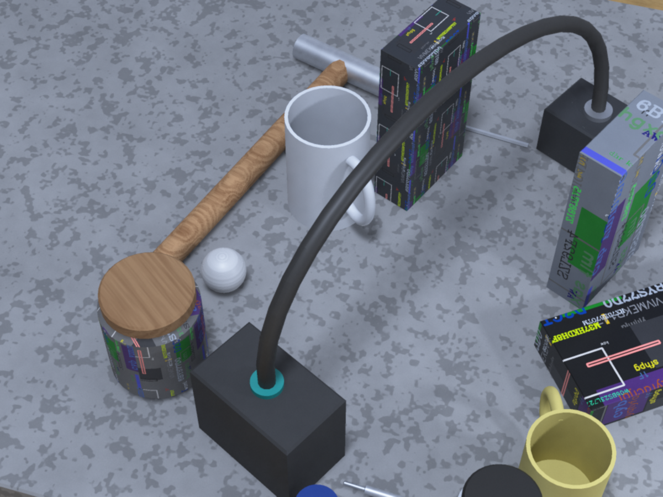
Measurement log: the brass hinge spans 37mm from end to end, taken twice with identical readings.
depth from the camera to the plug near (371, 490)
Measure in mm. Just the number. 935
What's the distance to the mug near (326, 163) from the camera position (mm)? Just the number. 1030
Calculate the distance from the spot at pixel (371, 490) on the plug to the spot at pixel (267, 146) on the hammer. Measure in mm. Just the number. 361
